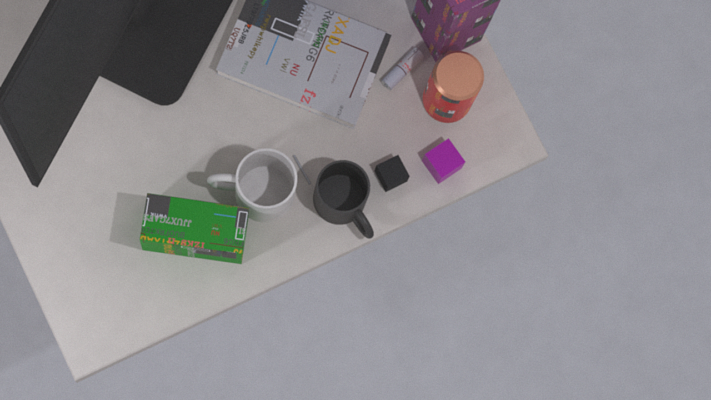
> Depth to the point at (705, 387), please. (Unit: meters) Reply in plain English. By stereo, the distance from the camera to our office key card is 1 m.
Relative to the camera, the point at (705, 387) sits at a depth of 2.97 m.
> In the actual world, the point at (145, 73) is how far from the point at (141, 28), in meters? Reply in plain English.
The straight-line distance between the point at (145, 73) and the point at (141, 28) is 0.06 m.
